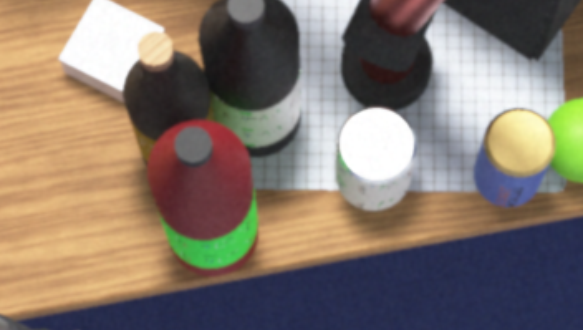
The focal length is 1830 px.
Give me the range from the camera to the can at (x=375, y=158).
roughly 1.68 metres
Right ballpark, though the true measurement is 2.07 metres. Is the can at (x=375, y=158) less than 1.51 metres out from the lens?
no
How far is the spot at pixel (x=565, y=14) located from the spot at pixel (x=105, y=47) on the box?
roughly 0.55 metres
